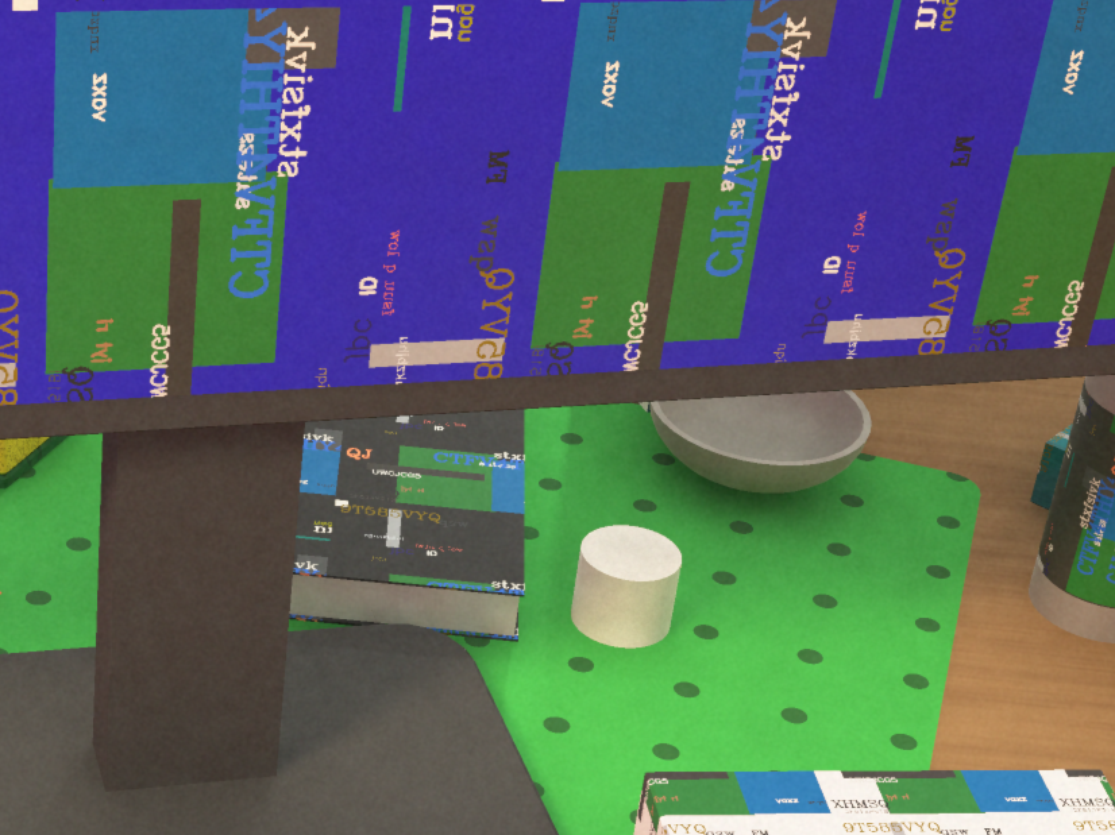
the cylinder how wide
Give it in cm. 3.5
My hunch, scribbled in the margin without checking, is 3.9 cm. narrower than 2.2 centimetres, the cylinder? no
